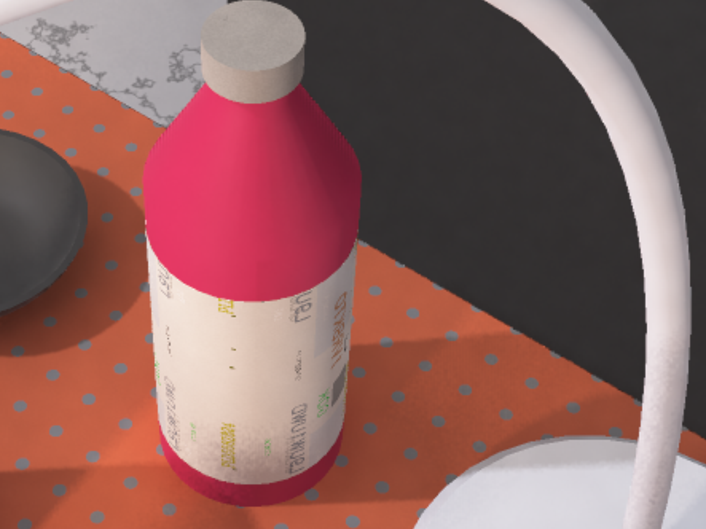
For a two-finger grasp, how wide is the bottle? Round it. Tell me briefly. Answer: About 7 centimetres.
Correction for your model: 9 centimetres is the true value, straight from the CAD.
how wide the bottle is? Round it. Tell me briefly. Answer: 9 centimetres
